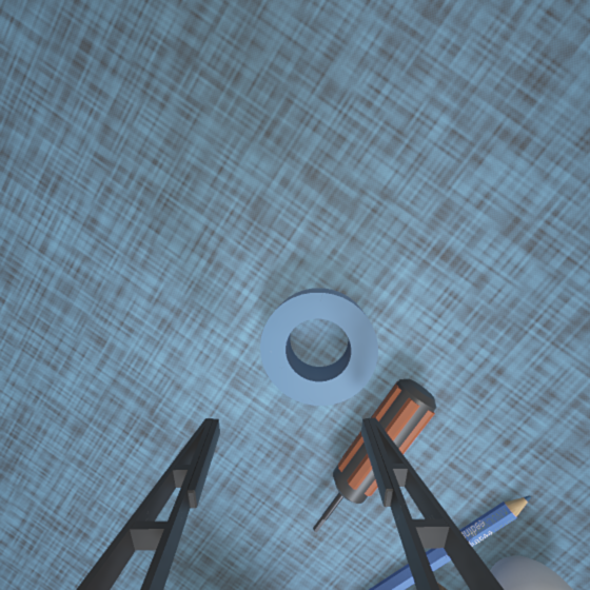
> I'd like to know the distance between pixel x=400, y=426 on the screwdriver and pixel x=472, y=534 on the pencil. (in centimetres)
Around 8.7 cm
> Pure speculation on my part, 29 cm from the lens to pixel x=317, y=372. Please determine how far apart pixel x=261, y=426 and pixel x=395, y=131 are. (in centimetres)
Around 17.4 cm
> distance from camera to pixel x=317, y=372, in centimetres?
Around 14.9 cm
